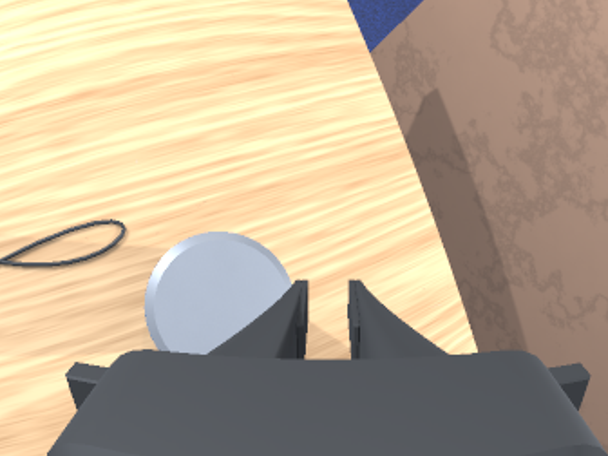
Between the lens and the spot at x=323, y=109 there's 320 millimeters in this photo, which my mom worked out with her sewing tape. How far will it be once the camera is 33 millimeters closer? 287 millimeters
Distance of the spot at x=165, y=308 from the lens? 162 millimeters
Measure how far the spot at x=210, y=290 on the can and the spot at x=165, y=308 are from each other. 19 millimeters
